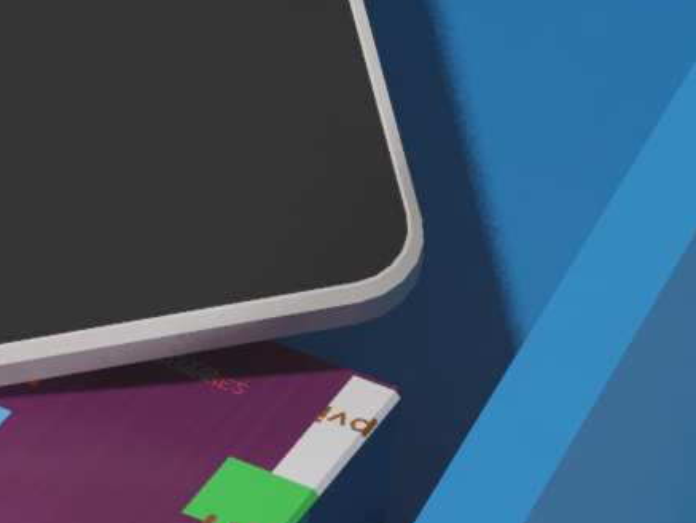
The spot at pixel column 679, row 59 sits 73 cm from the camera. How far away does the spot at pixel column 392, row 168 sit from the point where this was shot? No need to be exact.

64 cm.

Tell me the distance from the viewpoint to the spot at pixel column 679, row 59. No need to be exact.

73 cm.

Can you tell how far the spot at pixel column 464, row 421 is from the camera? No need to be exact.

69 cm.

